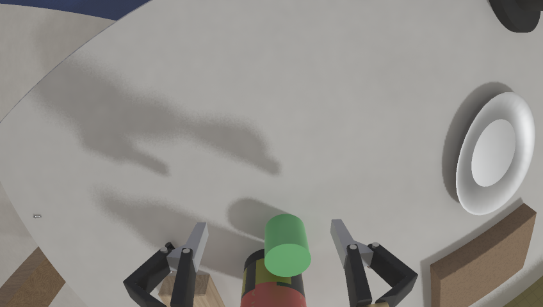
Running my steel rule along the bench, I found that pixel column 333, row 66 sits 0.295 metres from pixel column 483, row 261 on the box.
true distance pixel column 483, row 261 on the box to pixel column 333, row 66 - 0.295 metres
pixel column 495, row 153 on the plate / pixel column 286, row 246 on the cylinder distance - 0.238 metres
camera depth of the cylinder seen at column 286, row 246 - 0.187 metres
